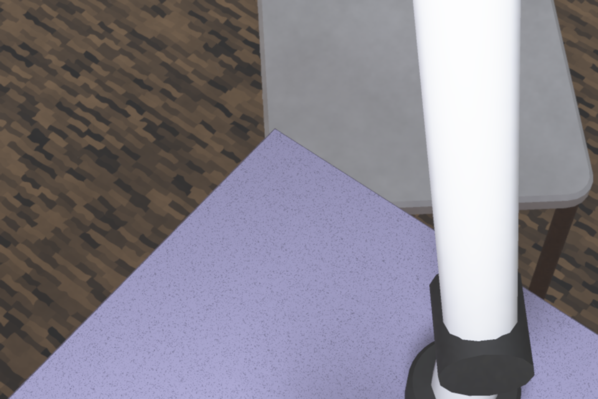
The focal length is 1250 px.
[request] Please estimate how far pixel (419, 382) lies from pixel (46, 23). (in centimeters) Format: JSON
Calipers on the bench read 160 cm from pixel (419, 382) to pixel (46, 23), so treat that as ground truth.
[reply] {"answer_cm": 160}
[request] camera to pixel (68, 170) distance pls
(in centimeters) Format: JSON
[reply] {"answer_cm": 224}
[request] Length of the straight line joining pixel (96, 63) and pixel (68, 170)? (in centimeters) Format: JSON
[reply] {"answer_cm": 25}
